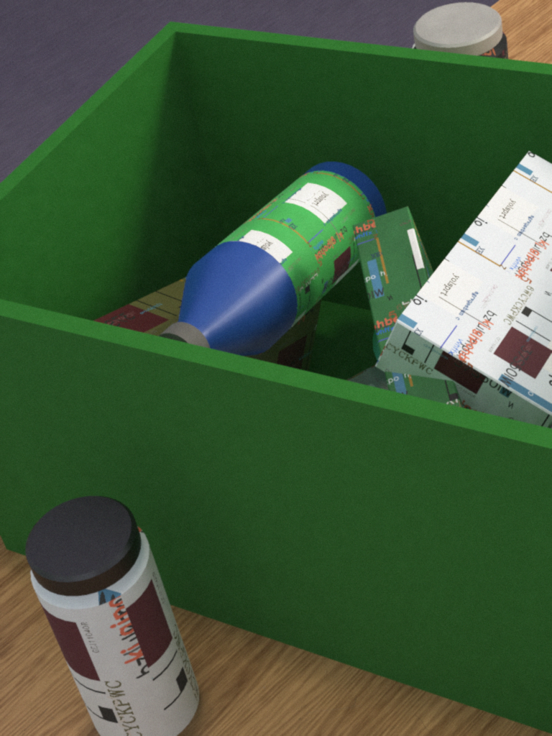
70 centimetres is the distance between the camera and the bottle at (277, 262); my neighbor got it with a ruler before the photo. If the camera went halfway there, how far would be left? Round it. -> That comes to 35 centimetres.
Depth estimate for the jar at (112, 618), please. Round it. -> The depth is 61 centimetres.
